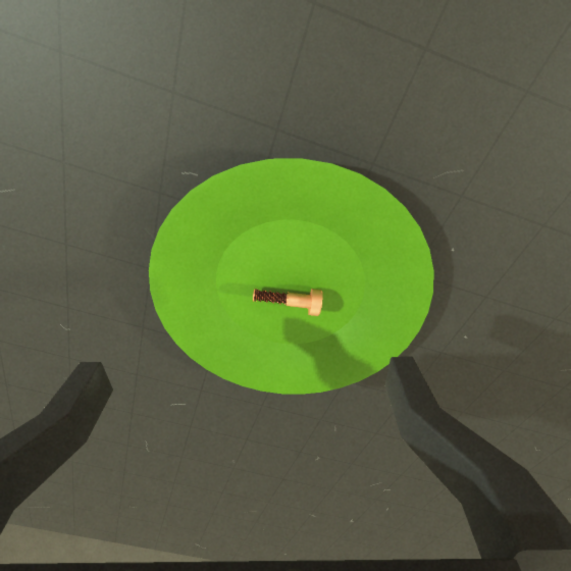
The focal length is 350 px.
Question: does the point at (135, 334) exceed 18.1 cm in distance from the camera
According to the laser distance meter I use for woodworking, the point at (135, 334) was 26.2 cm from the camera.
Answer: yes

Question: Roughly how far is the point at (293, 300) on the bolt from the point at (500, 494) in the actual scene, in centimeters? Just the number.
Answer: 14

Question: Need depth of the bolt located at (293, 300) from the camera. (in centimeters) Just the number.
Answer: 21.7

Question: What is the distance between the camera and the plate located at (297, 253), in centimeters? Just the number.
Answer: 21.3

